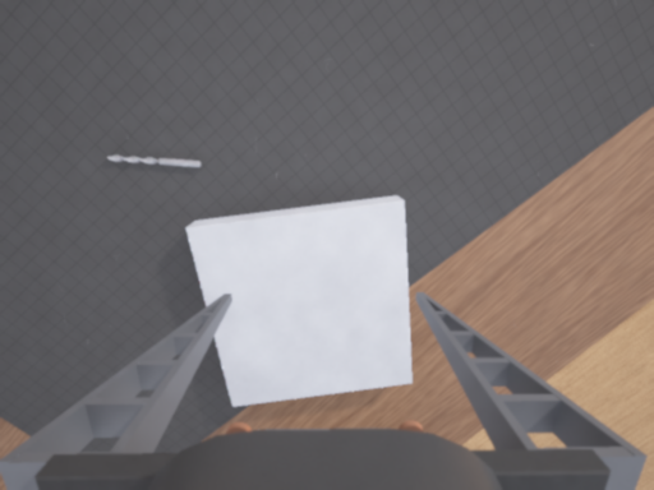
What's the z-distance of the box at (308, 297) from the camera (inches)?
Approx. 9.7 in.
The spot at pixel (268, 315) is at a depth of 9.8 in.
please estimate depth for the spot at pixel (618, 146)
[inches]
Approx. 9.6 in.
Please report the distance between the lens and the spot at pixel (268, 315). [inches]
9.8 in.
